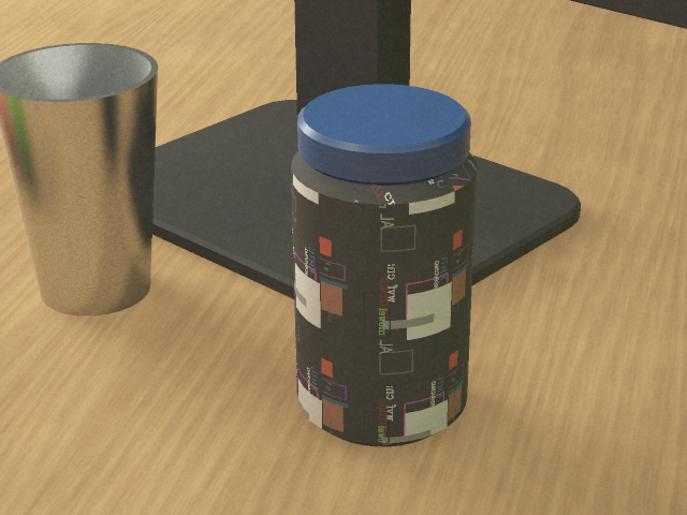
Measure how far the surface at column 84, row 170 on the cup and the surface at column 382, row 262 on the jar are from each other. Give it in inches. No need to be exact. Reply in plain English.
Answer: Around 6 inches.
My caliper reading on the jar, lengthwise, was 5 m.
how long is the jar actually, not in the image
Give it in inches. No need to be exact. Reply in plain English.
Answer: It looks closer to 5 inches, so I'd double-check that 5 m.
